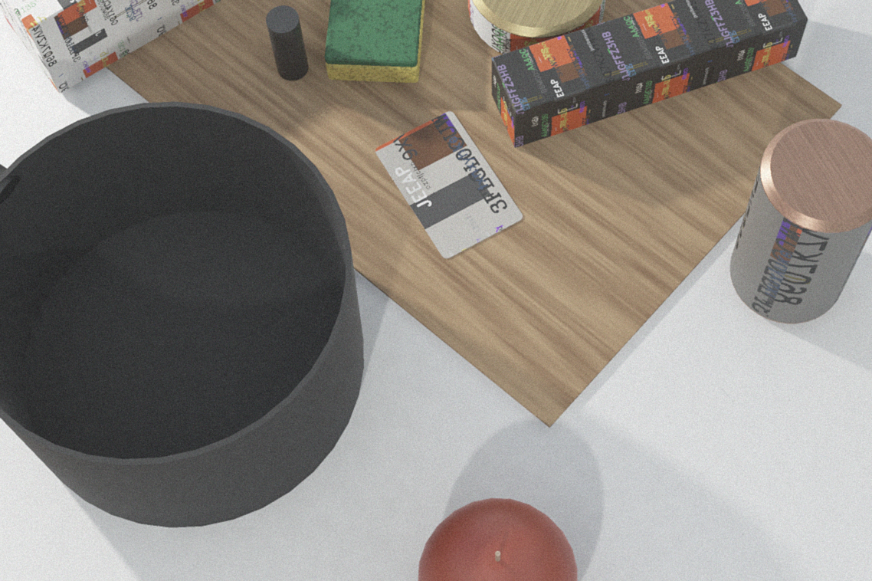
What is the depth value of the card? 907 millimeters
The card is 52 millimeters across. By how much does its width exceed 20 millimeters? 32 millimeters
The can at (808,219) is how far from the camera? 739 millimeters
